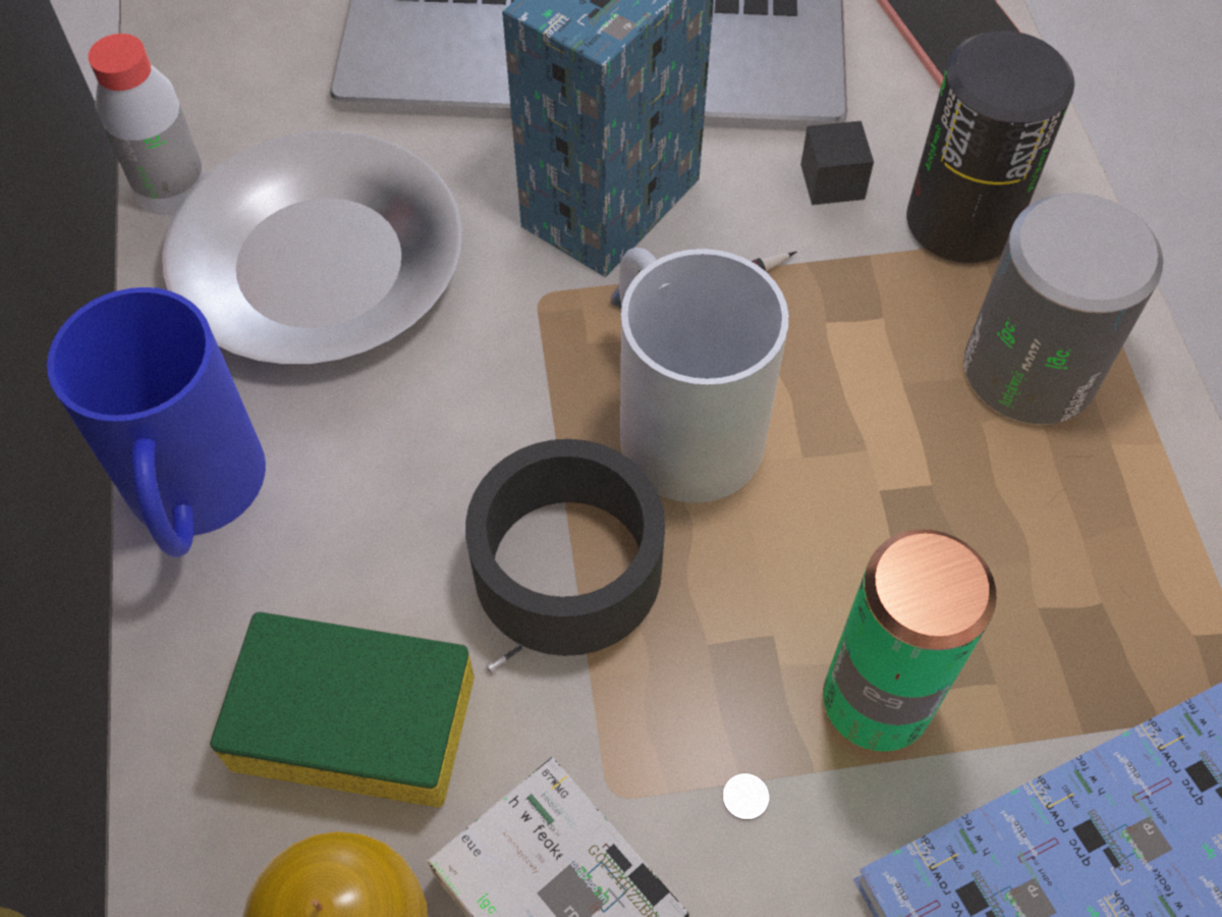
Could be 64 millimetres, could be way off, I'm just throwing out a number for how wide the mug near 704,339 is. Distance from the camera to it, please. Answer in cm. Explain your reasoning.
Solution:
True size ≈ 7.5 cm
Opposite edges: (621, 375), (778, 375)
Size in pixels = 778 − 621 = 157 px
Focal length ≈ 1360 px
Distance = focal length × true size / size in pixels = 1360 × 7.5 / 157 = 65.0 cm
